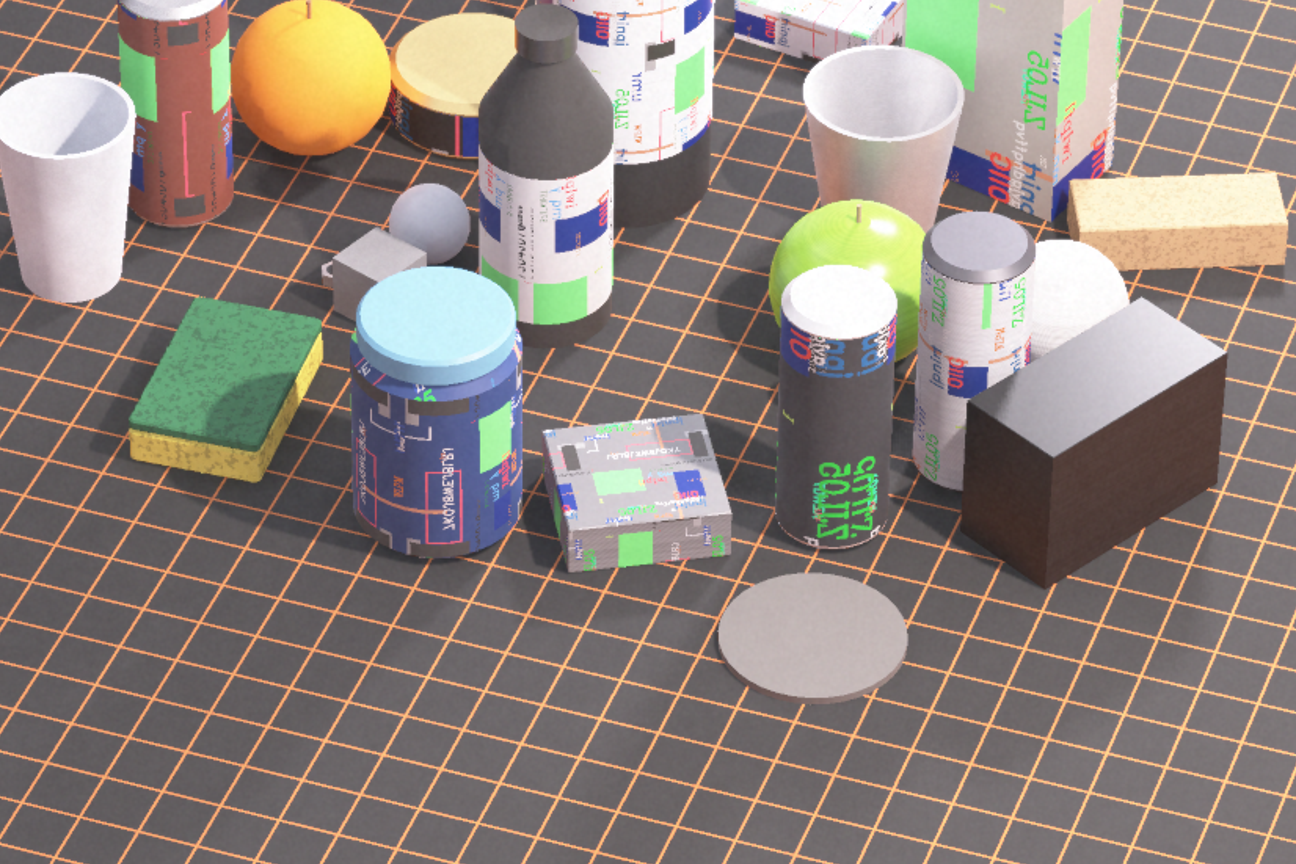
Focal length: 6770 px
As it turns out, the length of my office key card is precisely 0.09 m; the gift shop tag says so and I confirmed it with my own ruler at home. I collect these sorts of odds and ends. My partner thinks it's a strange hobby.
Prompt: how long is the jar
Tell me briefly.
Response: About 0.14 m, I think.

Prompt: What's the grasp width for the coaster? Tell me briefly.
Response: Approximately 0.09 m.

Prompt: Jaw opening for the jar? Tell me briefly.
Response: Roughly 0.08 m.

